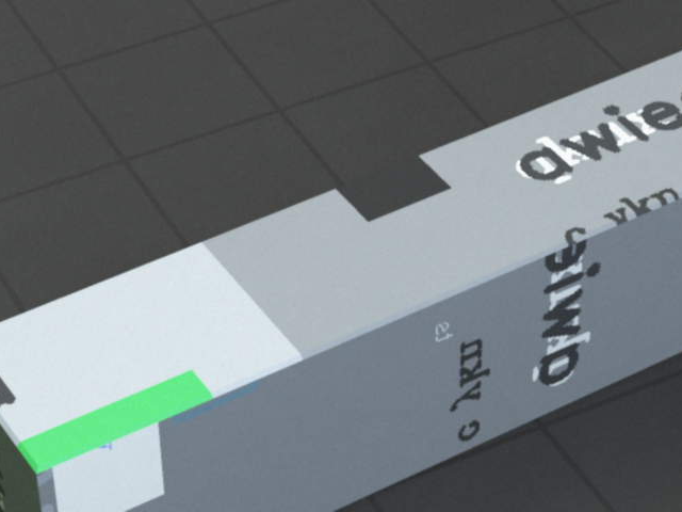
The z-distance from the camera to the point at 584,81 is 57.5 cm.
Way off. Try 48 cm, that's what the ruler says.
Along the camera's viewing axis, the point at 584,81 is 48 cm out.
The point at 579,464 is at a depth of 40.1 cm.
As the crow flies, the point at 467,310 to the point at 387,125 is 9.5 cm.
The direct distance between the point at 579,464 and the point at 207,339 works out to 7 cm.
